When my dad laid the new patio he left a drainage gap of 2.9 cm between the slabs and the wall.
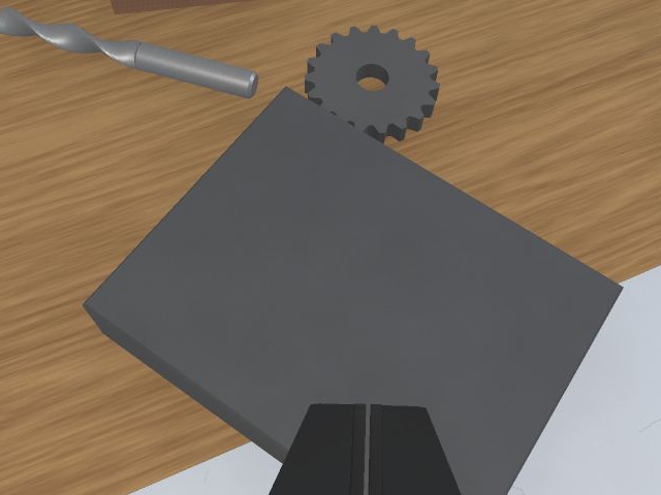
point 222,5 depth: 30.3 cm
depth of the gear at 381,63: 28.2 cm
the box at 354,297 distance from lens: 22 cm
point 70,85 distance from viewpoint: 28.4 cm
